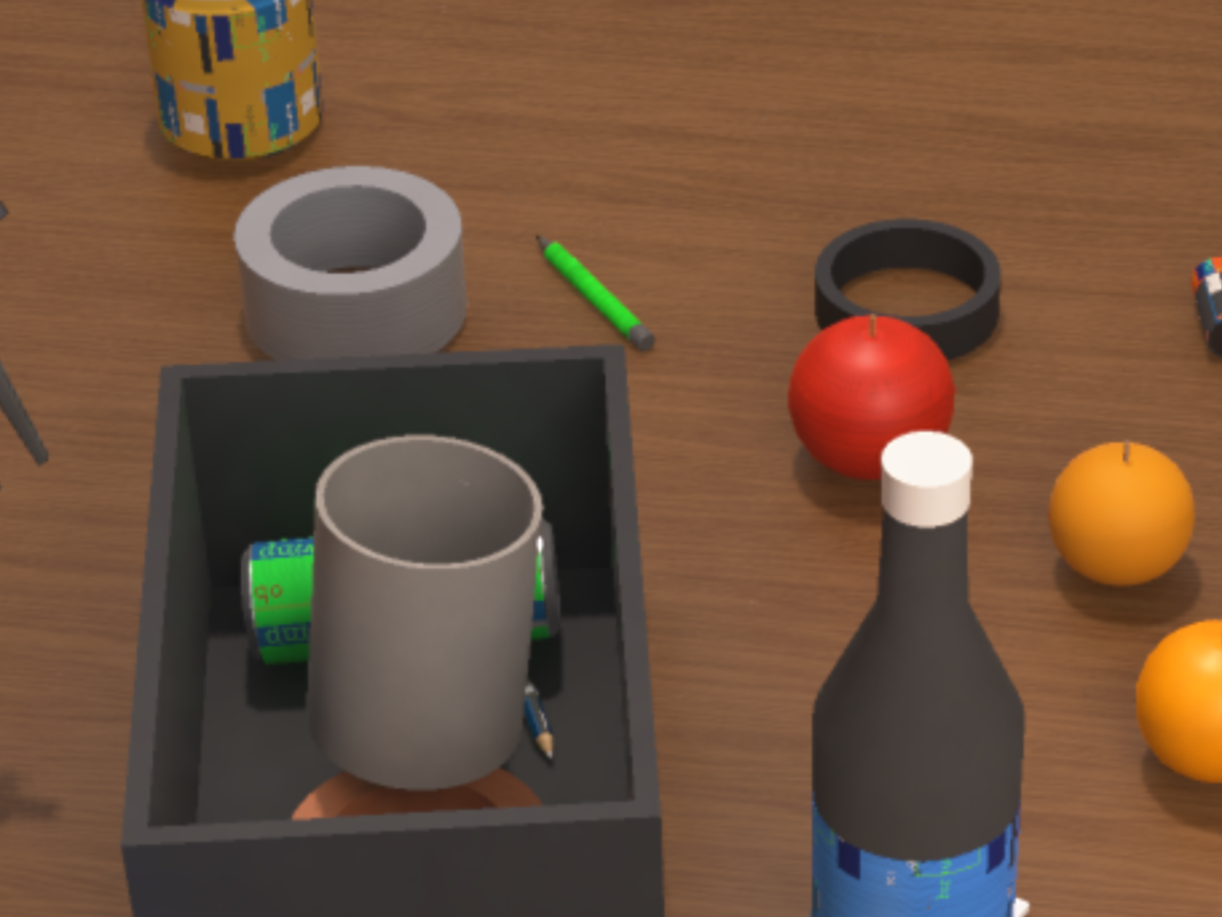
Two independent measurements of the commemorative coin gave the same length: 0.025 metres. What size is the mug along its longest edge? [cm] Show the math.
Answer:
Depth ≈ 146.6 cm
Edges: (416, 787), (430, 439)
Size in pixels = √((430 − 416)² + (787 − 439)²) = 348 px
Focal length ≈ 3620 px
Physical size = depth × size in pixels / focal length = 146.6 × 348 / 3620 = 14.1 cm
